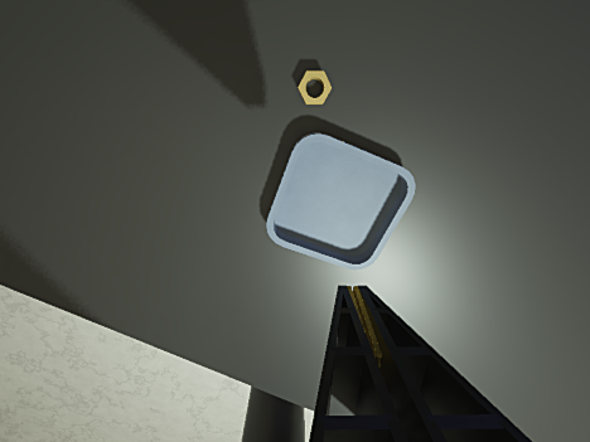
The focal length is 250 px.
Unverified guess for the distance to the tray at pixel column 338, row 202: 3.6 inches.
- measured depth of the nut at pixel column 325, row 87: 6.5 inches
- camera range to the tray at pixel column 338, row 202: 8 inches
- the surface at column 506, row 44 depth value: 6.4 inches
